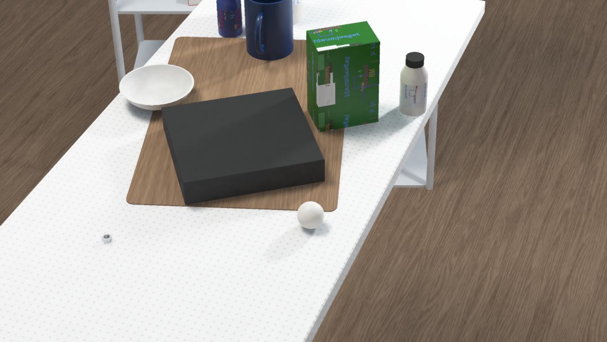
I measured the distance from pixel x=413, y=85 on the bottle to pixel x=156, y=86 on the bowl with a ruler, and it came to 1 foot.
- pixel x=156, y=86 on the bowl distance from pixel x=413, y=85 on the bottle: 1 foot
